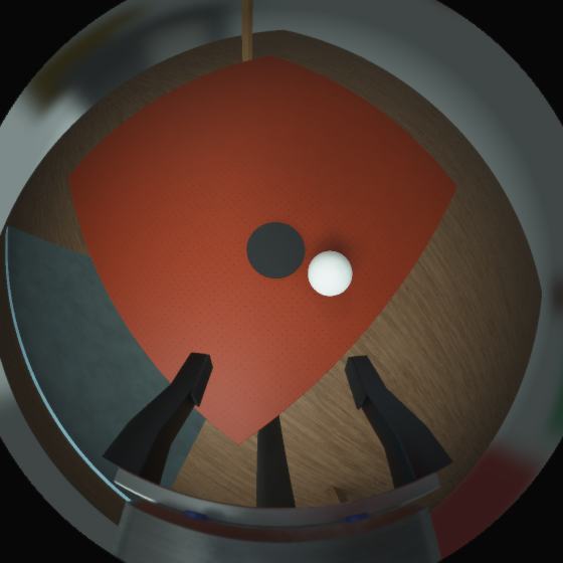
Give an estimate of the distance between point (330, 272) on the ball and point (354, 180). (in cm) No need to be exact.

22

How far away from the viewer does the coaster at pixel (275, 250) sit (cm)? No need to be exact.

29

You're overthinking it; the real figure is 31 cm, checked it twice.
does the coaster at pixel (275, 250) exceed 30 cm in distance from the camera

yes

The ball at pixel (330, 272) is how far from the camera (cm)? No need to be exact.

25

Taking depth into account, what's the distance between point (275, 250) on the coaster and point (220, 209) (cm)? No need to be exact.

12

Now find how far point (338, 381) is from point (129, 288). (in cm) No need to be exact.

132

